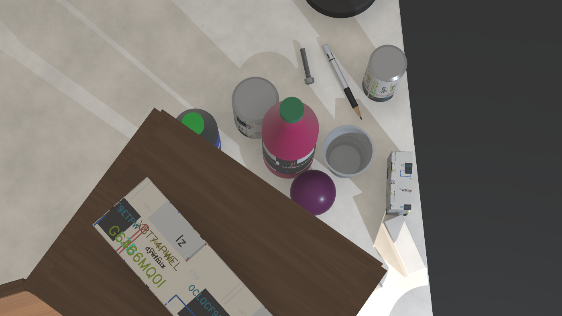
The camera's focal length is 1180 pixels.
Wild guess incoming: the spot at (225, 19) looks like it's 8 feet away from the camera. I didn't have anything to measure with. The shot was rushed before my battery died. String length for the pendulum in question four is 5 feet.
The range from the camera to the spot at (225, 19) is 6 feet.
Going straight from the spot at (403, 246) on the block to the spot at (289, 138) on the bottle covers 1 foot.
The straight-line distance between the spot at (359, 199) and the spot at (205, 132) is 1 foot.
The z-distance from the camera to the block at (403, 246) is 6 feet.
